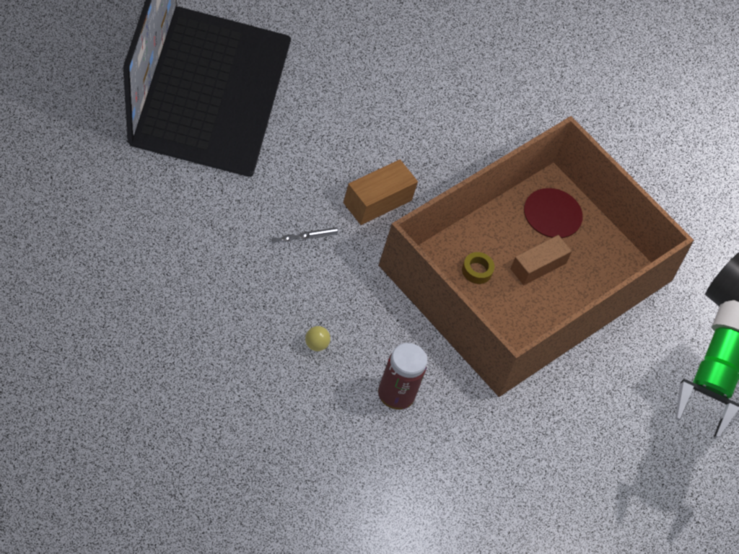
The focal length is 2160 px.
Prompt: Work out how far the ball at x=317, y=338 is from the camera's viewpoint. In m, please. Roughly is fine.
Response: 3.4 metres

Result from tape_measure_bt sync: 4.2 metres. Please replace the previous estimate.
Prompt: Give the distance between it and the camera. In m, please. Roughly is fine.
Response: 4.2 metres

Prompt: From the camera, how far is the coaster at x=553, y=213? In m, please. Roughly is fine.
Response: 4.5 metres

